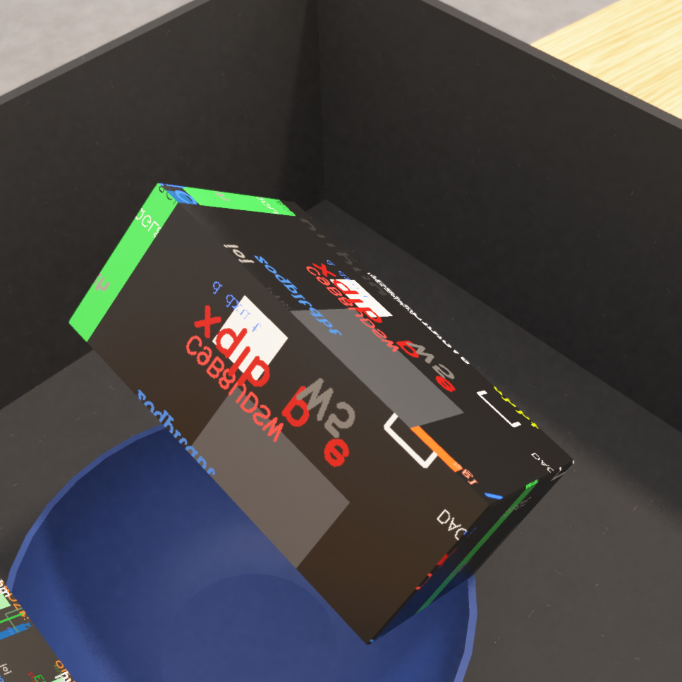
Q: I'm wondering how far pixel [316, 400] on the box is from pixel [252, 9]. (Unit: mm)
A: 270 millimeters
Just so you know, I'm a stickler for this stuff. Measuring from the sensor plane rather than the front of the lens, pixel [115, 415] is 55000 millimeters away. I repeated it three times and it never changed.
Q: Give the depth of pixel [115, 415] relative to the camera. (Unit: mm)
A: About 567 millimeters, going by the photo. Is 55000 millimeters a typo?
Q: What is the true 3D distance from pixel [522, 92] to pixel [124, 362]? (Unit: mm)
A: 233 millimeters
